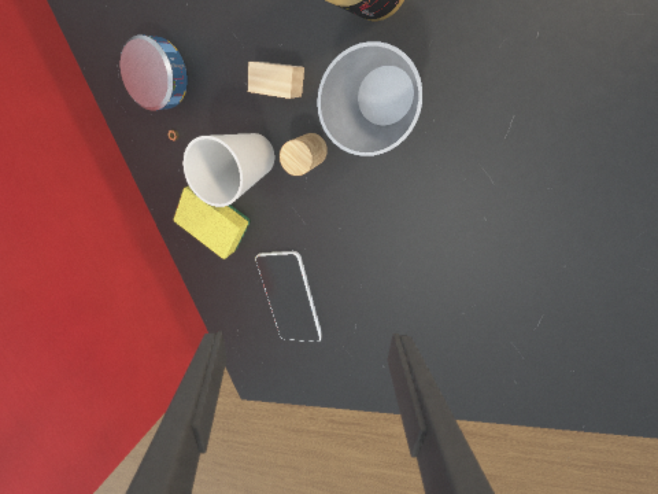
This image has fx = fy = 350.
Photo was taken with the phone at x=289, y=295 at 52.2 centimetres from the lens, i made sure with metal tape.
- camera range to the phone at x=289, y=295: 52.2 centimetres.
